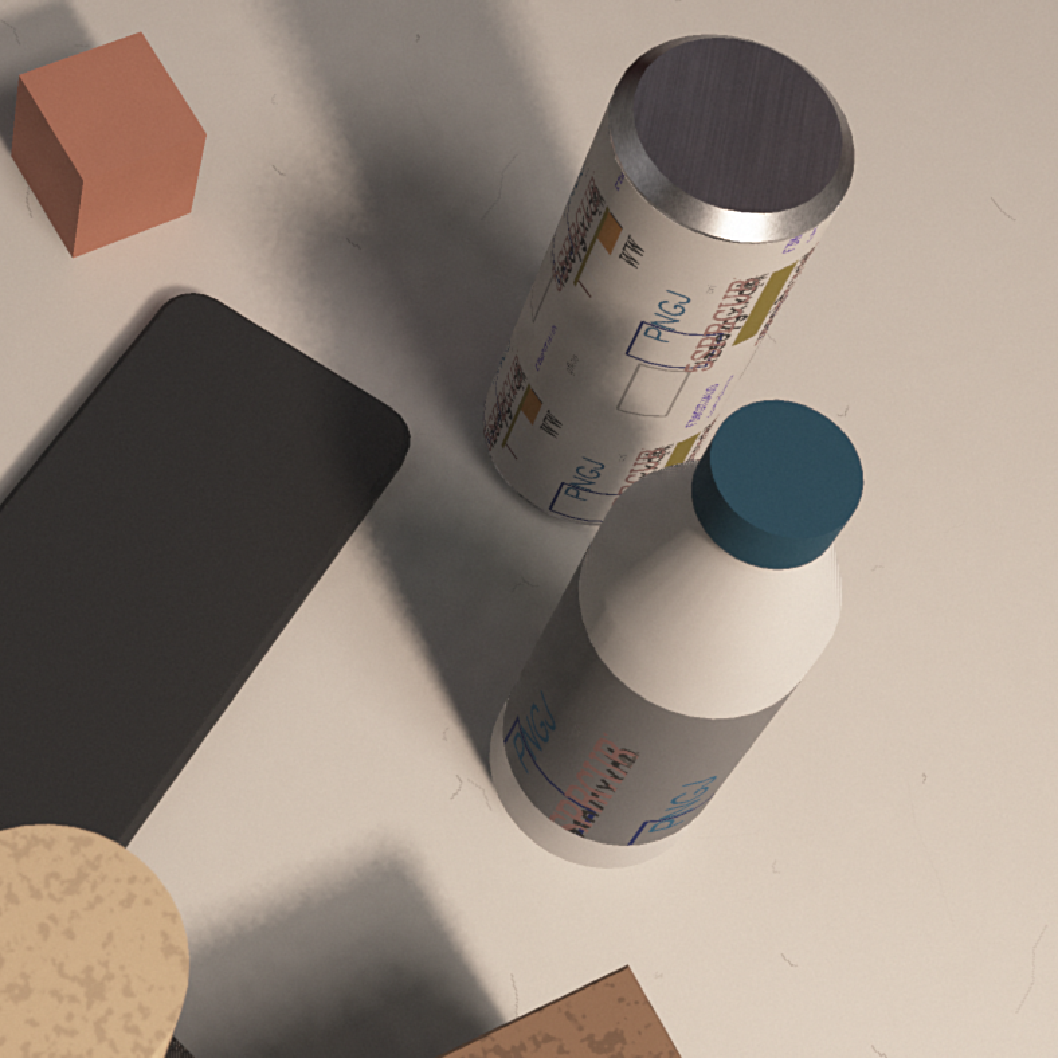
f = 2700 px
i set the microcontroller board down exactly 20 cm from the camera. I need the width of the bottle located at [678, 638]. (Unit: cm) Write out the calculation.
Depth ~ 54.8 cm
Edges: (583, 557), (782, 704)
Apparent span = sqrt((782 - 583)**2 + (704 - 557)**2) = 247 px
Physical span = depth * apparent span / focal length = 54.8 * 247 / 2700 = 5.0 cm
